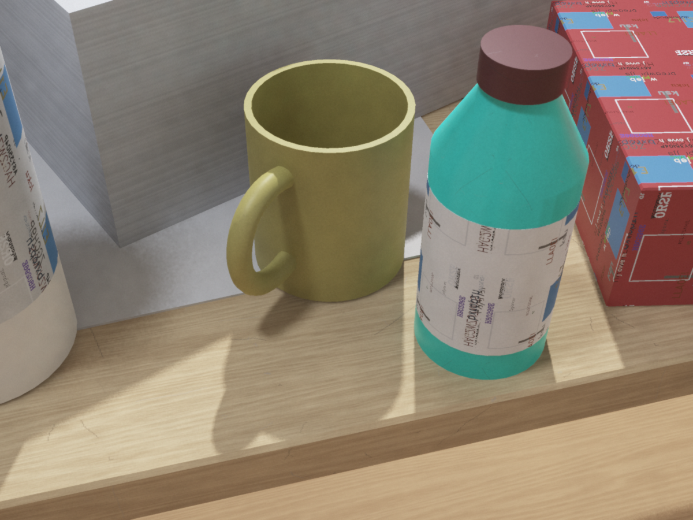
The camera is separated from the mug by 34.9 cm.
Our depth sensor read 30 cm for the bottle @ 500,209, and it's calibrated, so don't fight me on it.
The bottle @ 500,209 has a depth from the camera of 30 cm.
